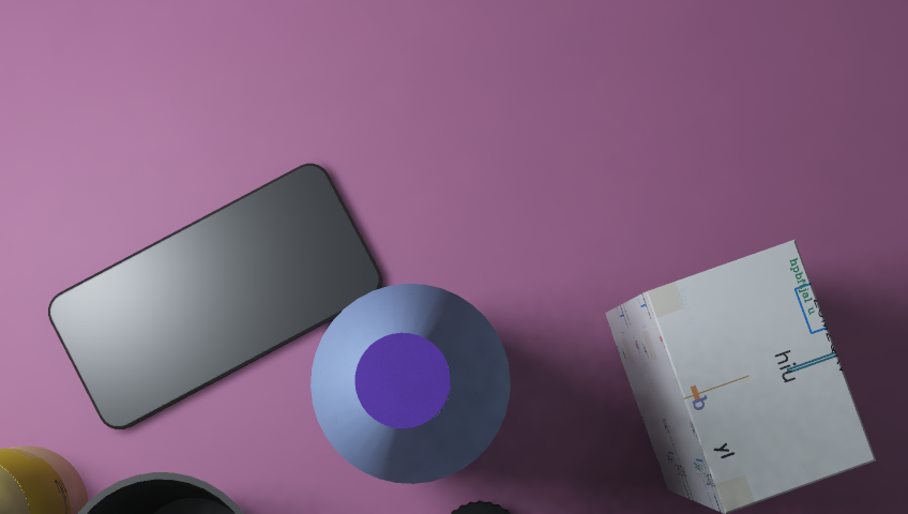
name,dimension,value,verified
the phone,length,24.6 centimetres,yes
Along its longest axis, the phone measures 24.6 centimetres.
